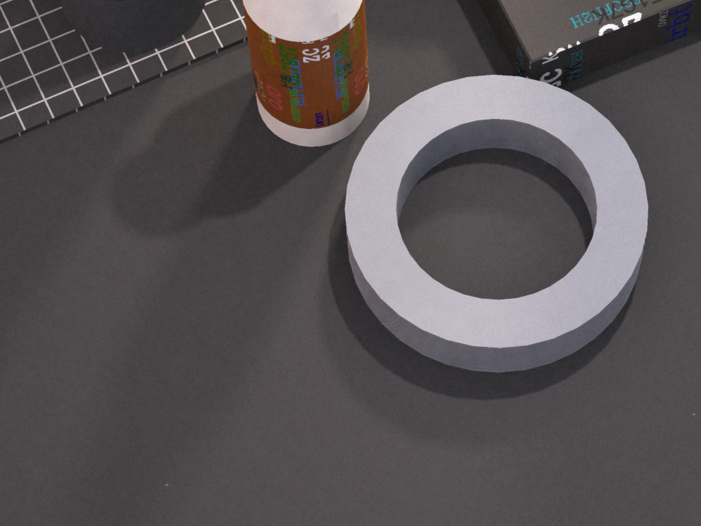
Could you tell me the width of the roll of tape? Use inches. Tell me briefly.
For the roll of tape, the width is 4.5 in.
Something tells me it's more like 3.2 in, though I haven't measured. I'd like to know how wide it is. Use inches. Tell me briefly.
Edge to edge, the roll of tape spans 4.5 in.
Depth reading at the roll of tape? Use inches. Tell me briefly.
The distance between the lens and the roll of tape is 36.2 in.
